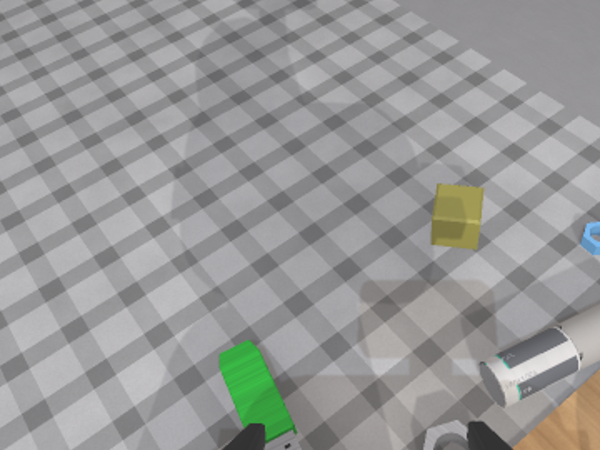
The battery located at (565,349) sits 195 mm from the camera.
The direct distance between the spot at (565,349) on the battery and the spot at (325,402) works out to 91 mm.
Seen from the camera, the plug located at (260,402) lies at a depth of 214 mm.
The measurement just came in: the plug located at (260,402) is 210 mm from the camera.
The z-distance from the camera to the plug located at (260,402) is 210 mm.
